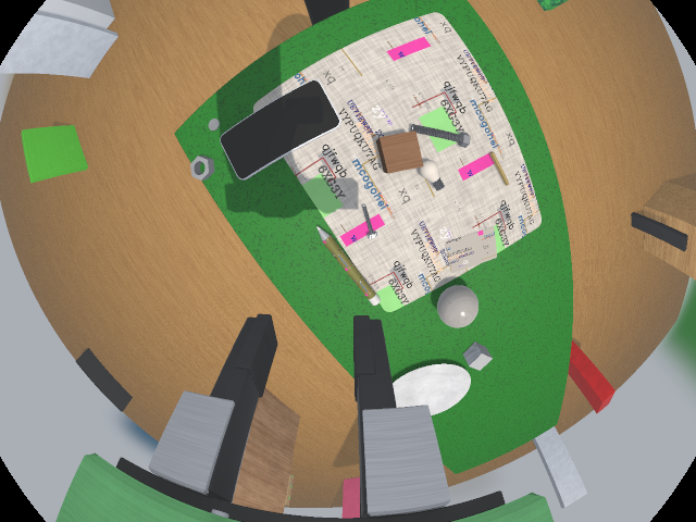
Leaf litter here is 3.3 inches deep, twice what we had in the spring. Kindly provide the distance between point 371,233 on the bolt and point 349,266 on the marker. 2.2 inches.
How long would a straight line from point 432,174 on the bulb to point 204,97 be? 45.1 inches.
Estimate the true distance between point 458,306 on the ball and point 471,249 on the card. 3.6 inches.
